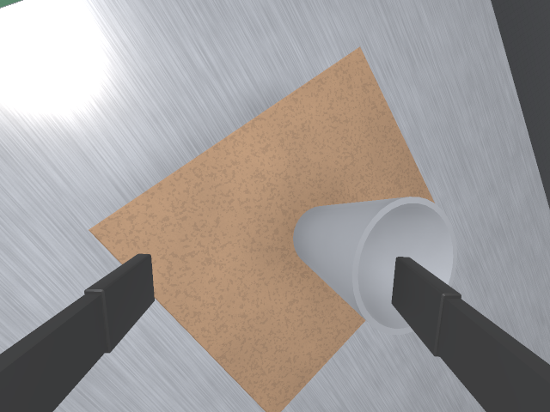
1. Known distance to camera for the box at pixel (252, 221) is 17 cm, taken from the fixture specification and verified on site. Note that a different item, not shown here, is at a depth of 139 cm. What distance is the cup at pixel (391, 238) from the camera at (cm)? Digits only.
15.8
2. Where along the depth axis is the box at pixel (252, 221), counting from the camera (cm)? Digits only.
17
